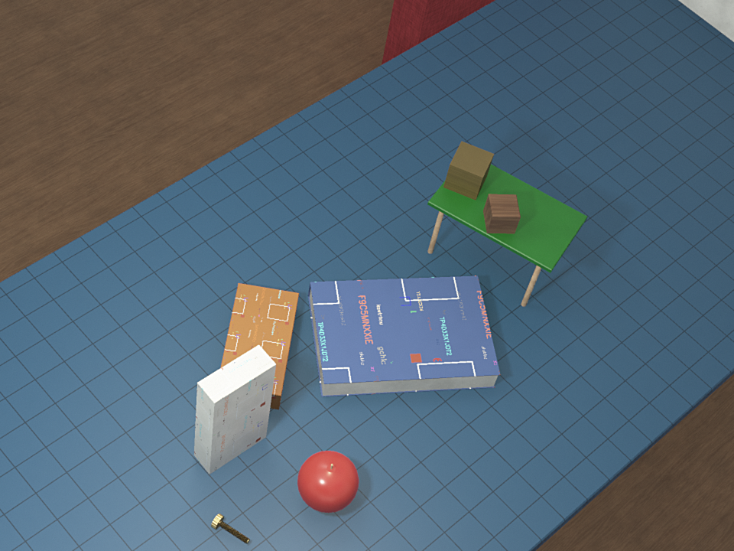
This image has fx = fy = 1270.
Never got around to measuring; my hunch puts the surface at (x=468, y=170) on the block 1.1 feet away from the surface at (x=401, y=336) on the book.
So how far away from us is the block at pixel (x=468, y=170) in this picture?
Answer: 5.8 feet
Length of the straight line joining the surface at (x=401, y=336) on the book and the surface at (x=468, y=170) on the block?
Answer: 0.8 feet
